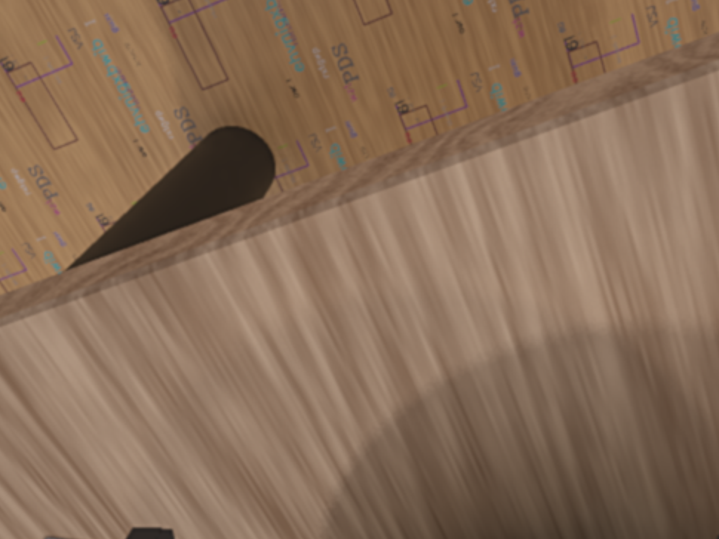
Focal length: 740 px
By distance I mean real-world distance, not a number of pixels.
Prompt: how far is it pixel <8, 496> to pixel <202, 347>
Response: 3.8 in.

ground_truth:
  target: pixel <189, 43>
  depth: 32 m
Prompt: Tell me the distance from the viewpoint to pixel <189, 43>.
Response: 32 m can't be right. It looks like about 32.1 in.

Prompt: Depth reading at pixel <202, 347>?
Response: 8.9 in.

